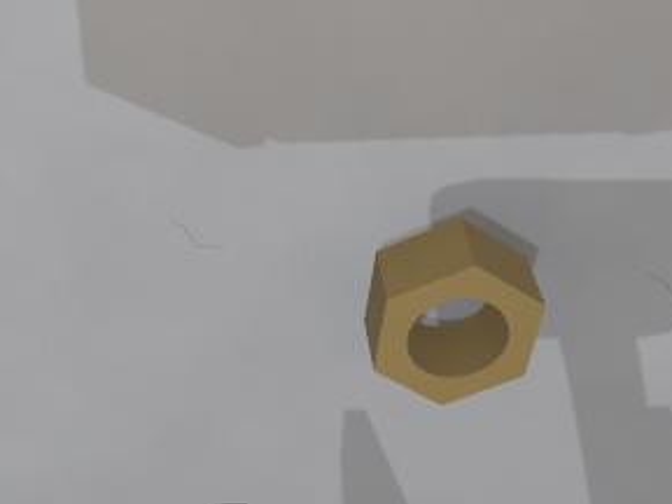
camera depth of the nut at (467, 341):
25.1 cm.
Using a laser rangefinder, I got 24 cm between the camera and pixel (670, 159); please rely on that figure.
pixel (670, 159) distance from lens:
24 cm.
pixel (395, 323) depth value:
23.5 cm.
